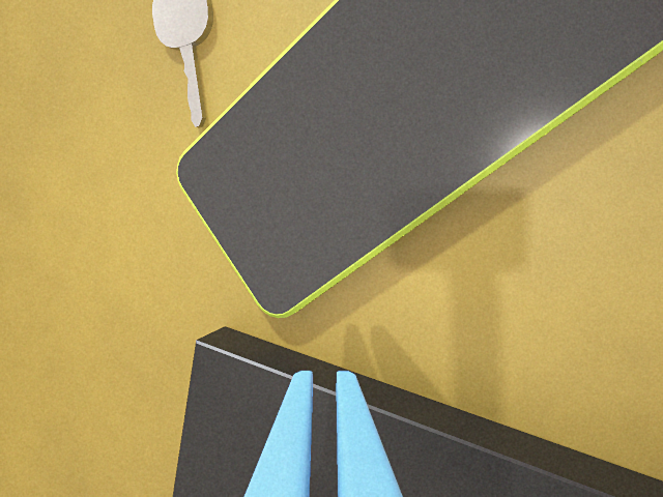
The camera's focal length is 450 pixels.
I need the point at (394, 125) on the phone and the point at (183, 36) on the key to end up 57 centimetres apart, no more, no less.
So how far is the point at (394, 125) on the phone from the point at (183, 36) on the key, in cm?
9.4 centimetres
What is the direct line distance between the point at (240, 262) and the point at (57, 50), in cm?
13.4 centimetres
